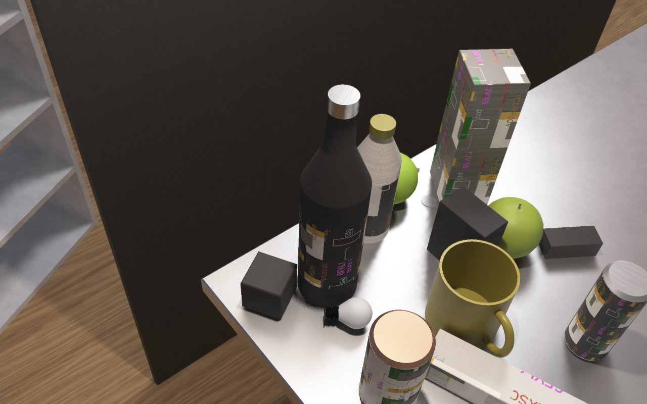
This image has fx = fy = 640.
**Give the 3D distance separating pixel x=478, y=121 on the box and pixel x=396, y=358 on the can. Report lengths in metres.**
around 0.333 meters

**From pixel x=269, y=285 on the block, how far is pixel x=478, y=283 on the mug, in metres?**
around 0.261 meters

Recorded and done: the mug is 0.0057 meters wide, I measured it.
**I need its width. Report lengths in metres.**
About 0.086 meters, going by the photo. Is 0.0057 meters a typo?

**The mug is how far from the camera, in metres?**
around 0.794 meters

